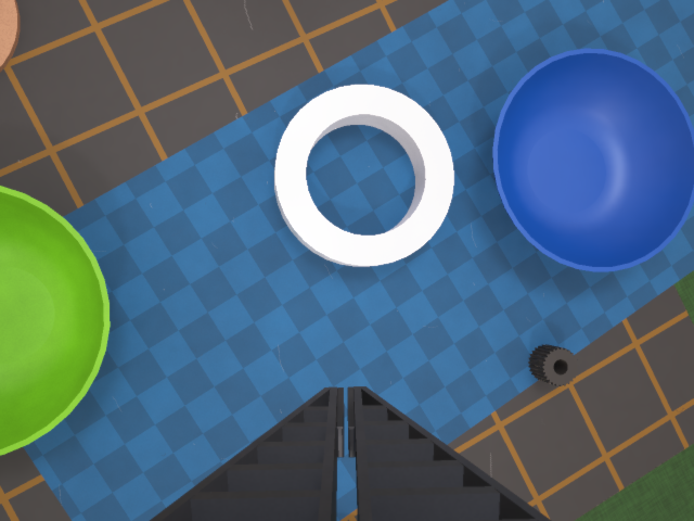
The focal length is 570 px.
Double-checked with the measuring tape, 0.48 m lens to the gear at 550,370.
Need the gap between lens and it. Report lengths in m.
The answer is 0.48 m.
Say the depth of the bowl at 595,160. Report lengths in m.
0.517 m from the camera.
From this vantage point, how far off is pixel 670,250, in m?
0.532 m.
